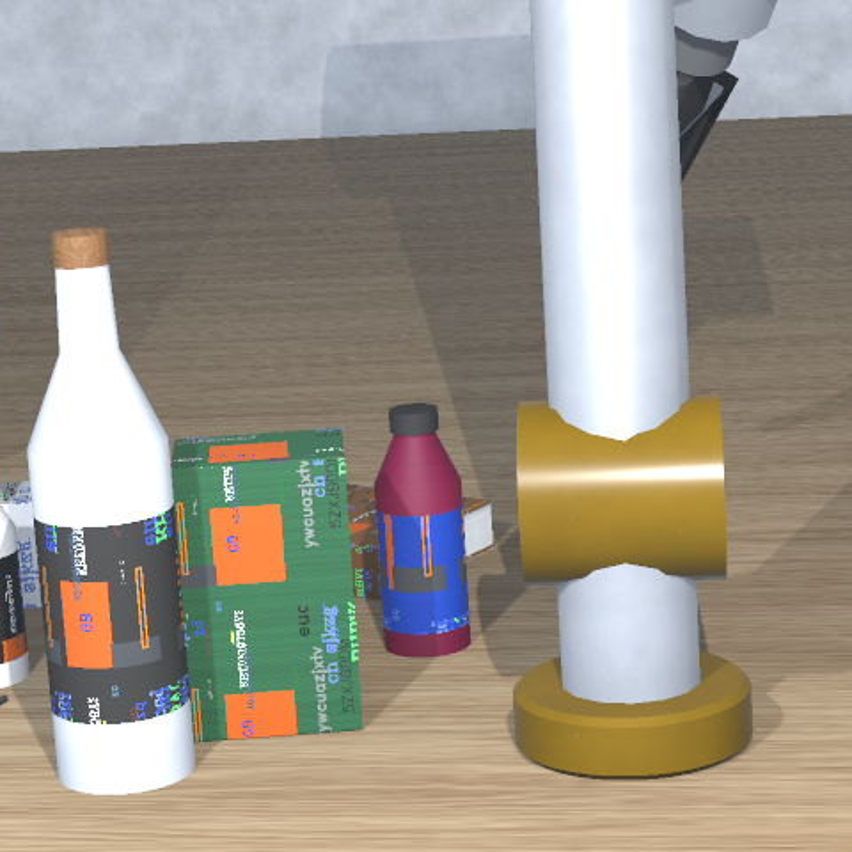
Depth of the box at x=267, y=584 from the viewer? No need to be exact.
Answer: 1.6 m
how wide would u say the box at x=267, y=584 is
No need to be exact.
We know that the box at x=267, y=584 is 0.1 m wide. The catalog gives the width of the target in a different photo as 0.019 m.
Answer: 0.1 m
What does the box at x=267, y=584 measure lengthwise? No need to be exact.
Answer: 0.2 m
